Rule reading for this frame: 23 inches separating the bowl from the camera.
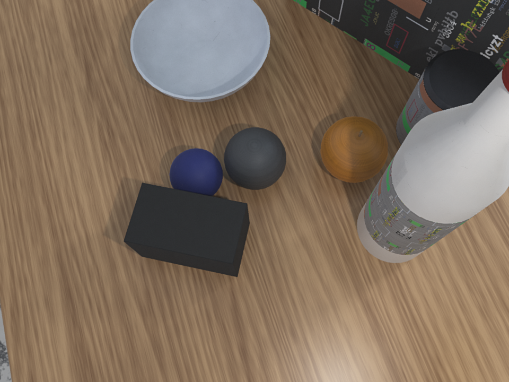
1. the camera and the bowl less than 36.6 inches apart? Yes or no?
yes
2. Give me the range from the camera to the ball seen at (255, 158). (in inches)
18.3
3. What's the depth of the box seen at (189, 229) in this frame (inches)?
17.2
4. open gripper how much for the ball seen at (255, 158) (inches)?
2.5
